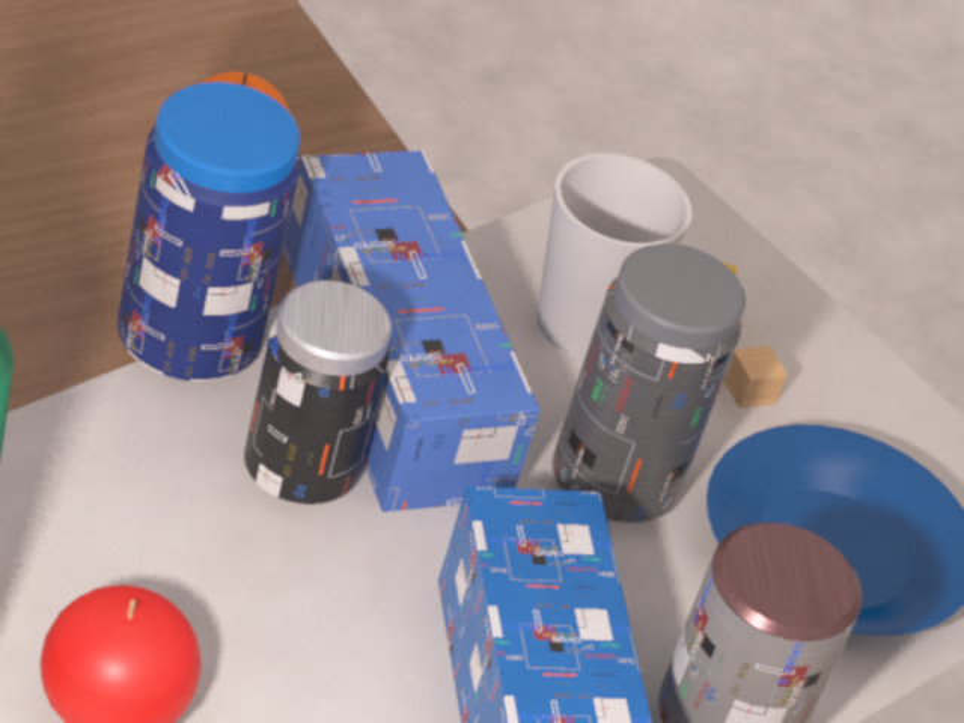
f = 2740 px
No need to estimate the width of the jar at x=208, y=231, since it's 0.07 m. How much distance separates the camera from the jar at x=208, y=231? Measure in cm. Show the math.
Real span = 7.0 cm, as given
Edges: (134, 217), (282, 246)
Apparent span = √((282 − 134)² + (246 − 217)²) = 151 px
Depth = focal length × real span / apparent span = 2740 × 7.0 / 151 = 127.0 cm
